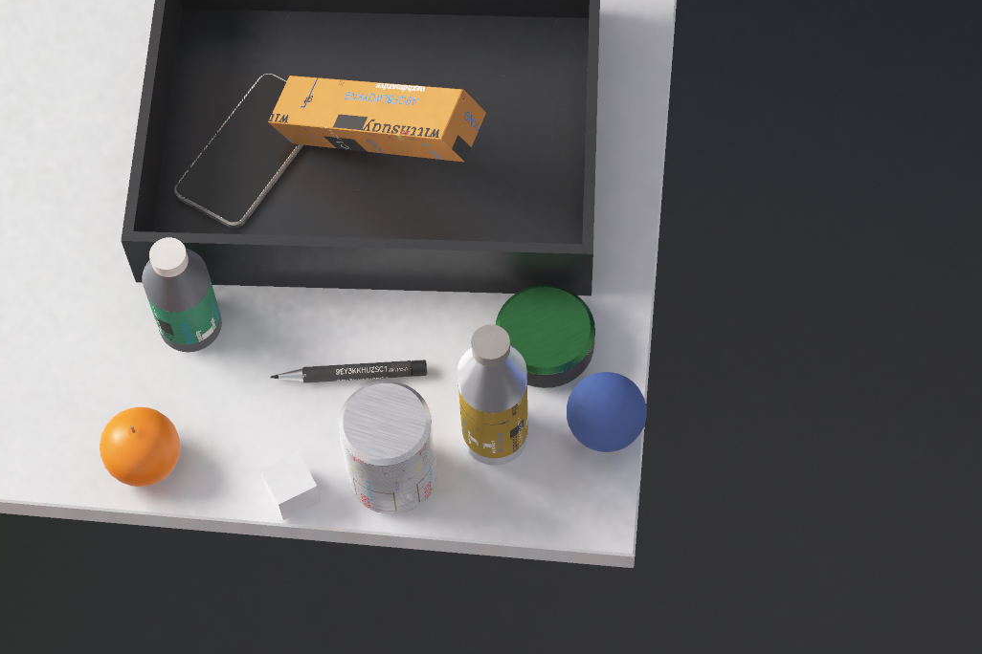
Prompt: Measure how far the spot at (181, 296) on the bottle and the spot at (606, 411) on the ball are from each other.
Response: 0.36m

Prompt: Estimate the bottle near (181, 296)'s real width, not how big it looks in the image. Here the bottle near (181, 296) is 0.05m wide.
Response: 0.05m

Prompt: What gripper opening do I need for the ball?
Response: 0.06m

